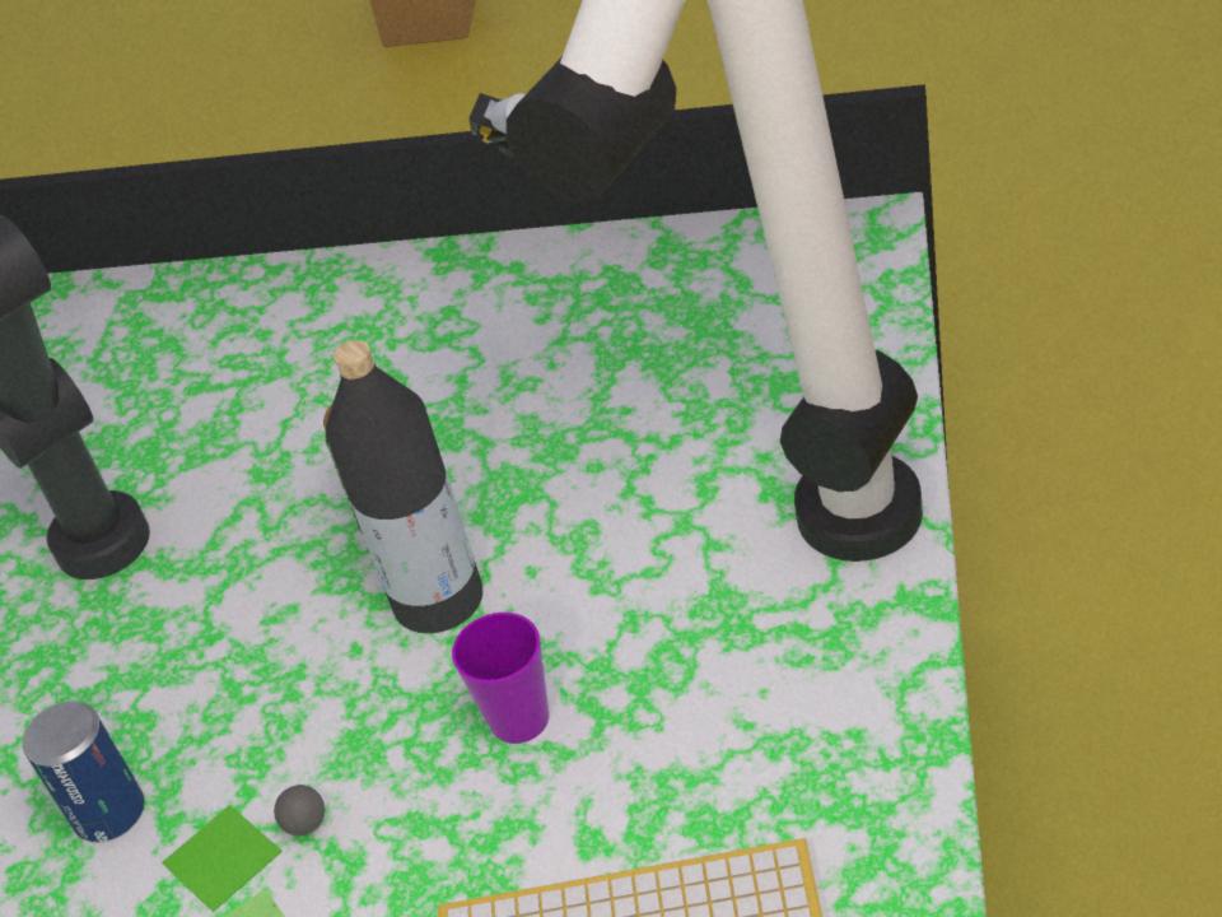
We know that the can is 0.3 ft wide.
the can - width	0.3 ft
